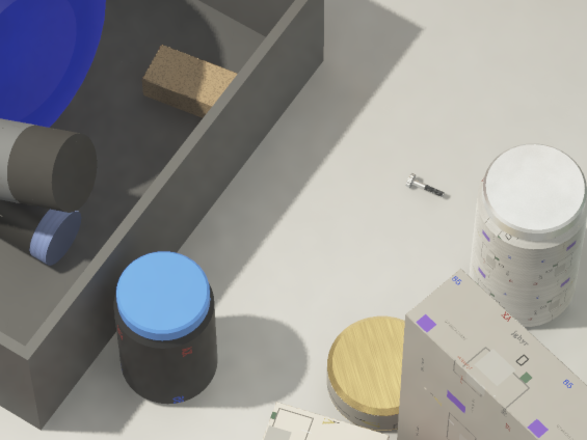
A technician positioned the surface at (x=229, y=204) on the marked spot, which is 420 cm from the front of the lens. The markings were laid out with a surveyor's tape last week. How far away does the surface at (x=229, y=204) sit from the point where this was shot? The camera is 420 cm from the surface at (x=229, y=204).
